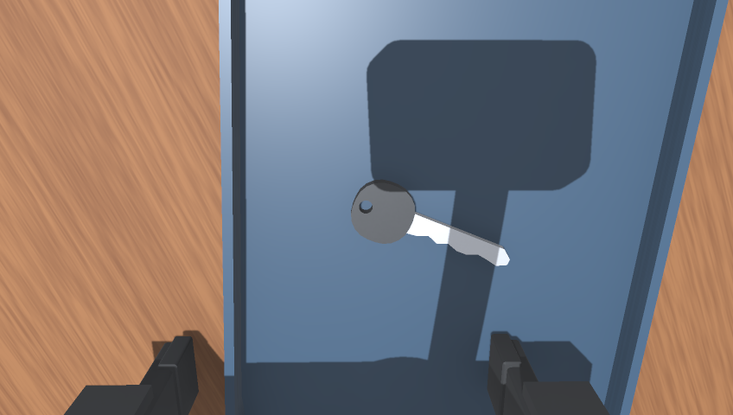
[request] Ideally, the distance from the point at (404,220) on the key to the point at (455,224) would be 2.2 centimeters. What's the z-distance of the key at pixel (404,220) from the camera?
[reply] Estimated at 16.3 centimeters.
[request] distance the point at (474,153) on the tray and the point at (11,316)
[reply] Somewhere around 15.6 centimeters.
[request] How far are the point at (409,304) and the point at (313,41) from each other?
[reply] About 8.5 centimeters, straight-line.
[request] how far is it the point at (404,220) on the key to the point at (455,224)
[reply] About 1.6 centimeters apart.
